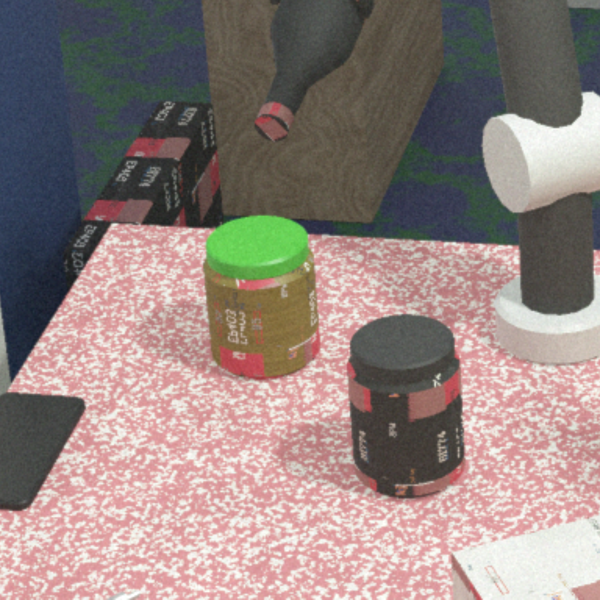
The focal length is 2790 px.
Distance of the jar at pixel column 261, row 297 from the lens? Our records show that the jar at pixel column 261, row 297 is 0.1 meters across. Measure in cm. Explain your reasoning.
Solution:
Actual span = 10.0 cm (your figure)
Endpoints: (206, 303), (316, 292)
Span in pixels = sqrt((316 - 206)^2 + (303 - 292)^2) = 111 px
Distance from the camera = focal length * actual span / span in pixels = 2790 * 10.0 / 111 = 251.4 cm
